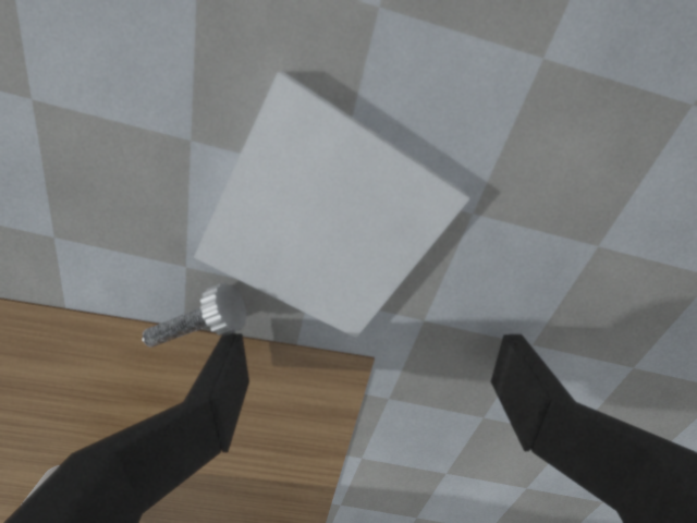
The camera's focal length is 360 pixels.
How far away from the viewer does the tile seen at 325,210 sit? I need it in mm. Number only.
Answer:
89
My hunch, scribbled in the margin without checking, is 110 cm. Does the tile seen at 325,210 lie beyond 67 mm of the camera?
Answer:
Yes.
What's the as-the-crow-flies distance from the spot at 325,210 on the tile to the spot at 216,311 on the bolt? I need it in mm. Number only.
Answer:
39
